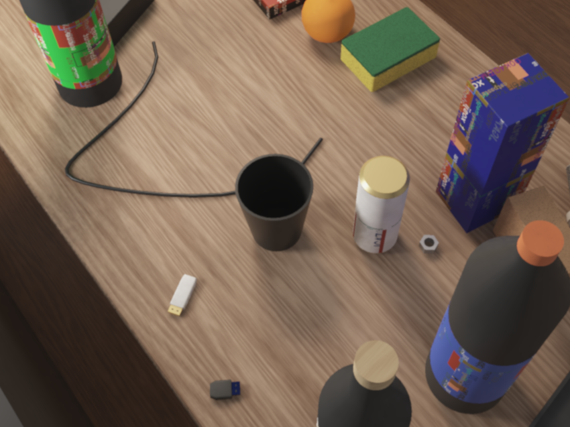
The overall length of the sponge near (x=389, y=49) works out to 4.7 inches.
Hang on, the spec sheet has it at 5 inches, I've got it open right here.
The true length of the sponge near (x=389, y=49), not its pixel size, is 5 inches.
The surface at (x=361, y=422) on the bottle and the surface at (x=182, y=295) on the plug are 14.3 inches apart.
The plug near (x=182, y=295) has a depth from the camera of 36.3 inches.
